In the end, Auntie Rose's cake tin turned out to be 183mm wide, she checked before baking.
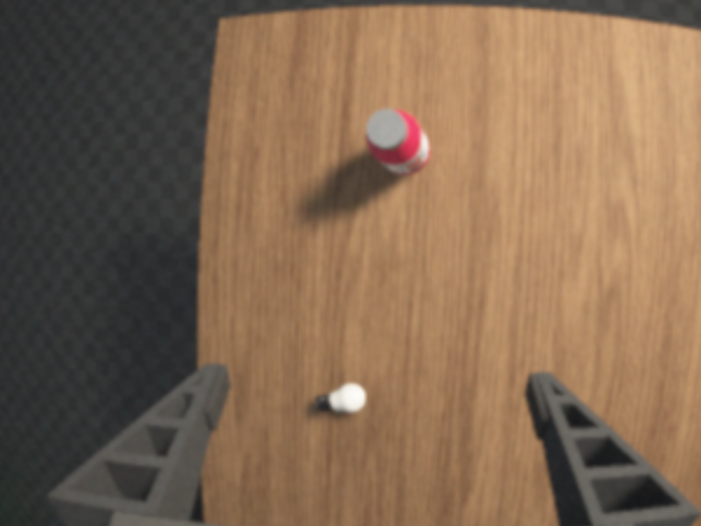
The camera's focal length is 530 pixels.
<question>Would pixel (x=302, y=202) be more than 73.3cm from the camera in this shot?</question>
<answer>No.</answer>
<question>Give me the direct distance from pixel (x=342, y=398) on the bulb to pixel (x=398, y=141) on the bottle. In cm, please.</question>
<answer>24.6</answer>
